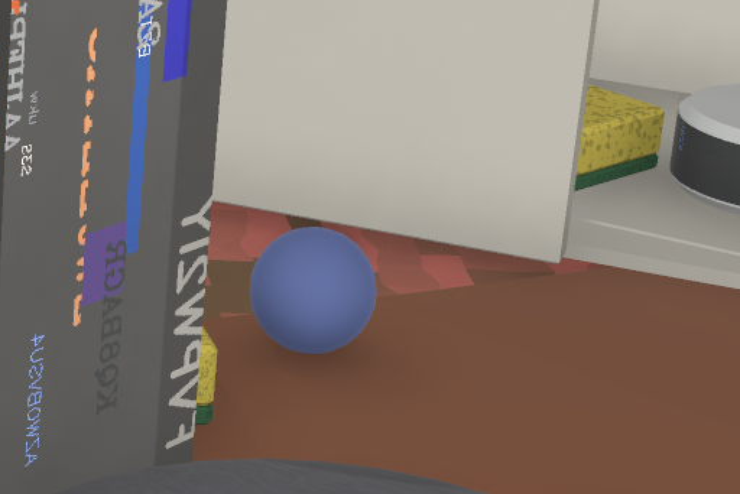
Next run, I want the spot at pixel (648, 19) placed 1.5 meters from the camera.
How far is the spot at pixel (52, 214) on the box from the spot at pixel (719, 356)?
roughly 0.301 meters

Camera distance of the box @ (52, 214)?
roughly 0.599 meters

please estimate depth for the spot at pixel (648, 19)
roughly 1.096 meters

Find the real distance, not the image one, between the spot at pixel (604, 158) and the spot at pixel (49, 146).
roughly 0.408 meters

